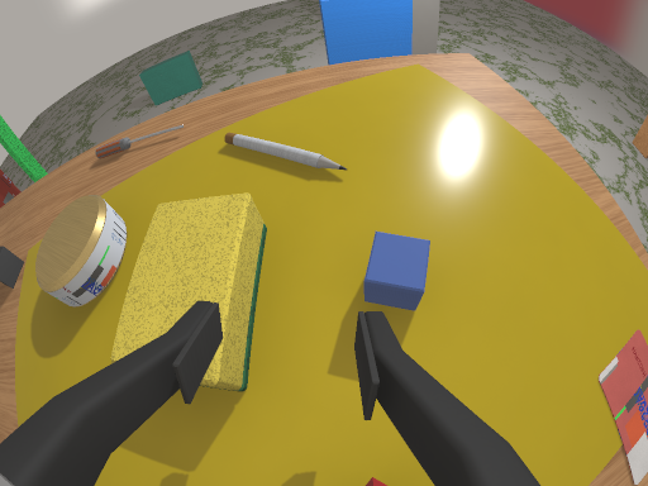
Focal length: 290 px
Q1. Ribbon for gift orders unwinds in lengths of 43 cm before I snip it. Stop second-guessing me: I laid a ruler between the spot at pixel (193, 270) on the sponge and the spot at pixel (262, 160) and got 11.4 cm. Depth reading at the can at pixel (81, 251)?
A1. Along the camera's viewing axis, the can at pixel (81, 251) is 14.4 cm out.

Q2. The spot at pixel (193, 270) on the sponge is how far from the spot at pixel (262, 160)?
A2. A straight line from the spot at pixel (193, 270) on the sponge to the spot at pixel (262, 160) would be 11.4 cm long.

